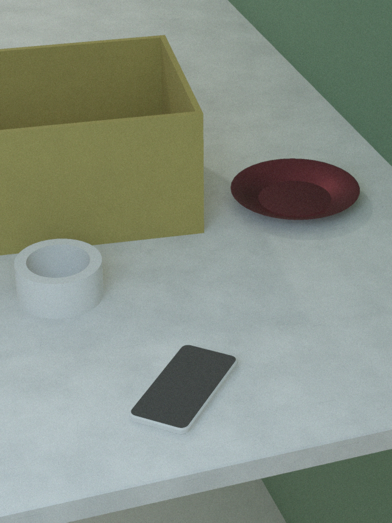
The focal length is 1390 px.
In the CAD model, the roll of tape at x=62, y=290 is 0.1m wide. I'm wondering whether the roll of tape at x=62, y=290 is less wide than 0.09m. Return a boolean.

False

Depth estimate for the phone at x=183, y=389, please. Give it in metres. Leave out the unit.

1.46

